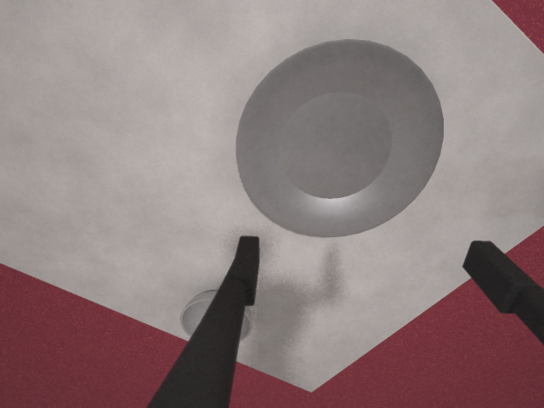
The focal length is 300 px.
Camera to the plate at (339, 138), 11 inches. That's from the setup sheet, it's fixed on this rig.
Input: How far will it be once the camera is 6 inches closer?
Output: That comes to 5 inches.
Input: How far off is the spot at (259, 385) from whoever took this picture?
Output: The depth is 77.8 inches.
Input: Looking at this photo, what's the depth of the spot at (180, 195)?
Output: It's 12.6 inches away.
